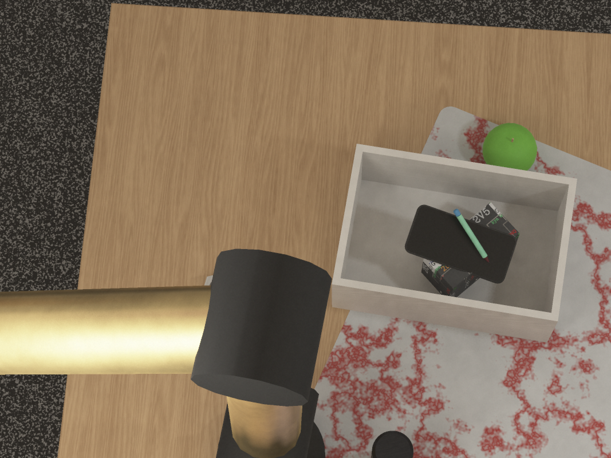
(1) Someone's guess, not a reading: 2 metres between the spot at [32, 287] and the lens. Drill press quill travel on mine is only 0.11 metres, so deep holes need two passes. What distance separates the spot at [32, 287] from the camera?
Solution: roughly 3.1 metres
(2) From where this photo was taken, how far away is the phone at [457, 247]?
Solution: roughly 2.3 metres
